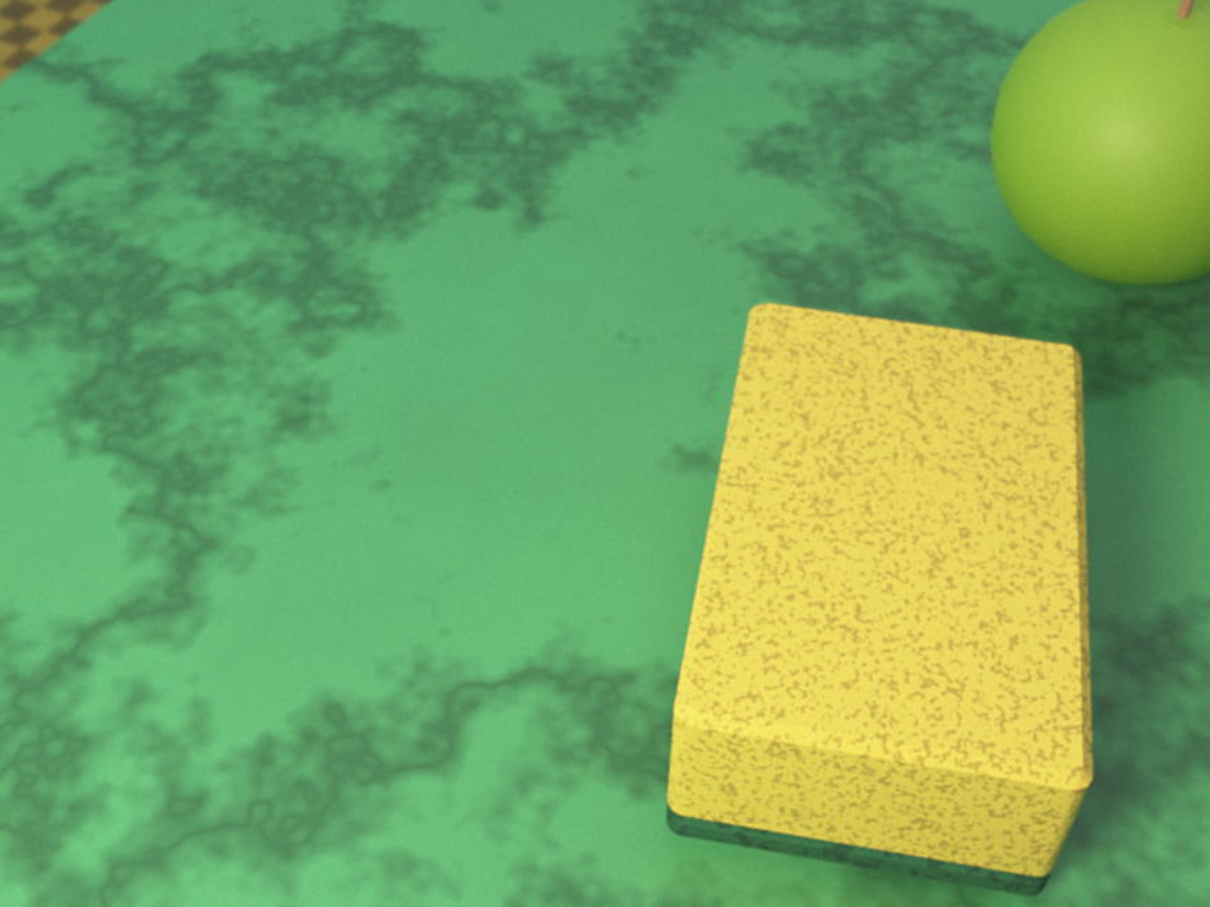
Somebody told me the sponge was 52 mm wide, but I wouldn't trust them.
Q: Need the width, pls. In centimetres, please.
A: around 6.6 cm
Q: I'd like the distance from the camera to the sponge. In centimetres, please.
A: around 26.8 cm
